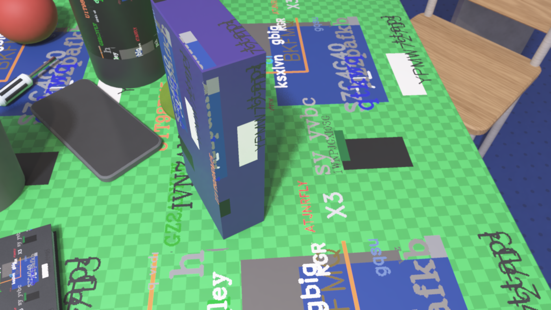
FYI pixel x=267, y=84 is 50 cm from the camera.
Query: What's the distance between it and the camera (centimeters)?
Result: 50 cm
